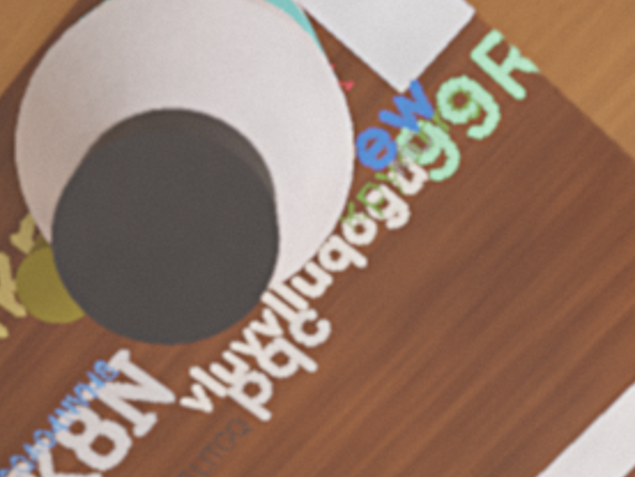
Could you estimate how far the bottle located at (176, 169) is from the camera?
The camera is 11.3 centimetres from the bottle located at (176, 169).

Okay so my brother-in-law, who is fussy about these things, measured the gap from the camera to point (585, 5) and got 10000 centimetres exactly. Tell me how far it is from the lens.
About 92 centimetres, going by the photo. Is 10000 centimetres a typo?

